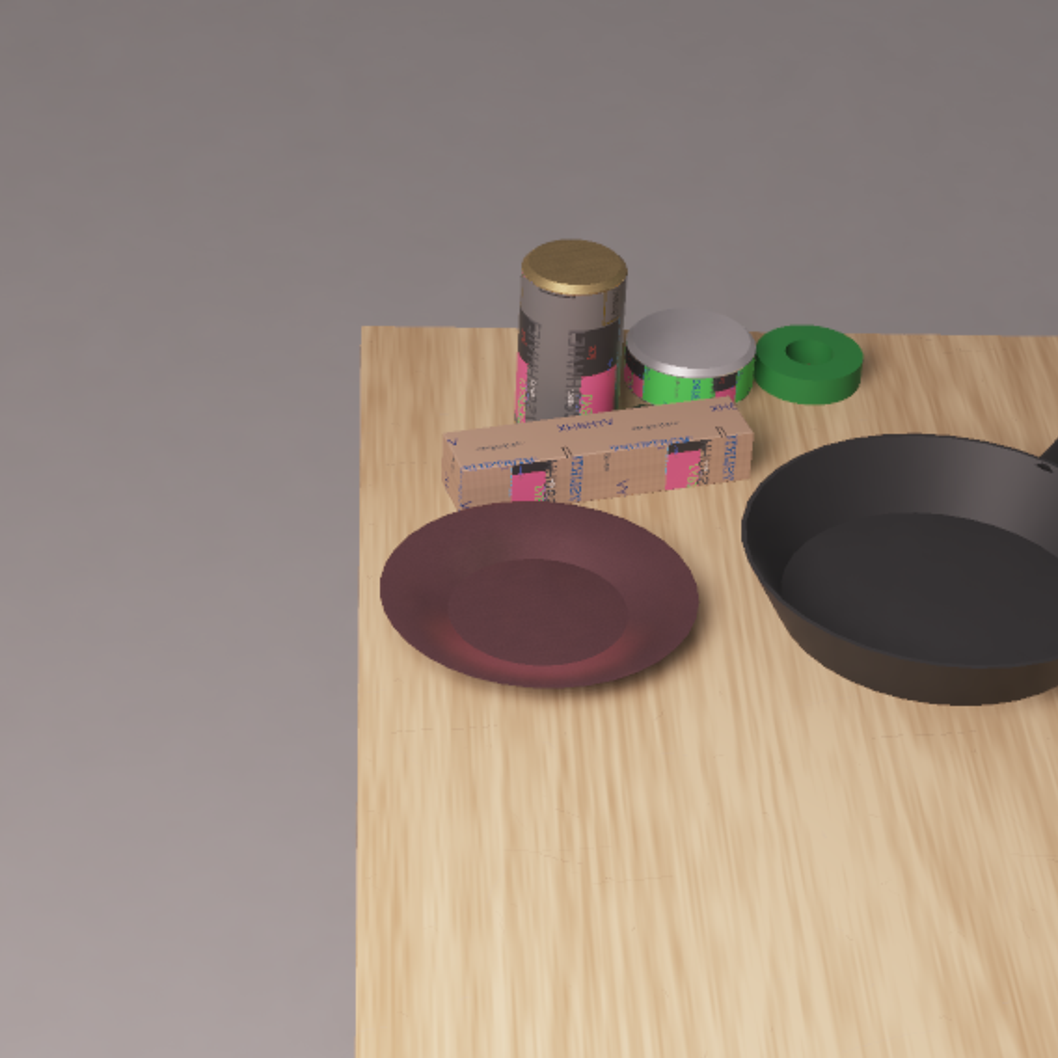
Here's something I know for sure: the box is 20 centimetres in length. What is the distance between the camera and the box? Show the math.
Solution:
Physical size: about 20.0 cm (as stated)
Endpoints: (441, 476), (753, 436)
Size in pixels = sqrt((753 - 441)^2 + (476 - 436)^2) = 315 px
Focal length: about 3090 px
Depth = focal length * physical size / size in pixels = 3090 * 20.0 / 315 = 196.2 cm
